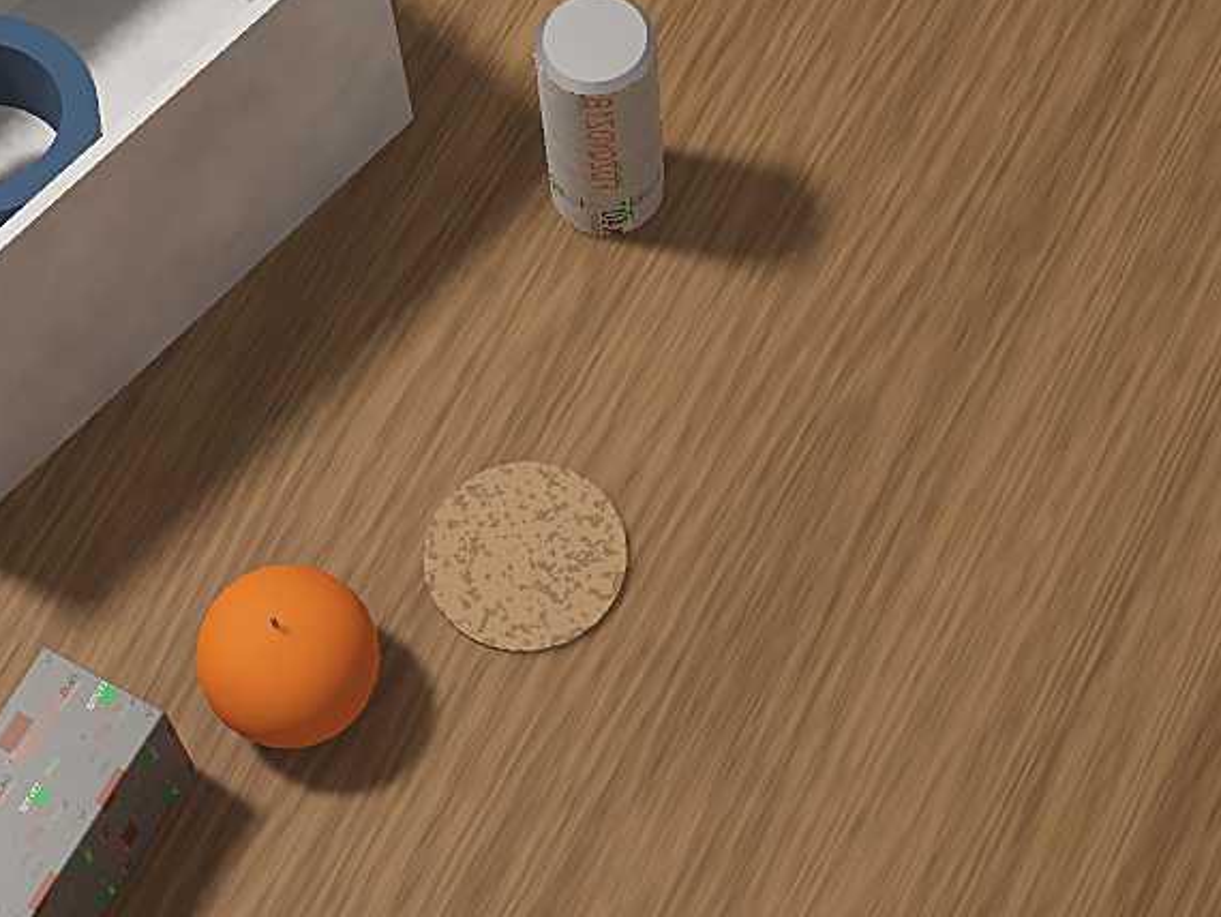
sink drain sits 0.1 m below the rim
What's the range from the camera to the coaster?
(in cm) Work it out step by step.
True span ≈ 8.9 cm
Opposite edges: (425, 558), (626, 558)
Span in the image = 626 − 425 = 201 px
Focal length ≈ 2980 px
Distance = focal length × true span ÷ span in the image = 2980 × 8.9 ÷ 201 = 132.0 cm
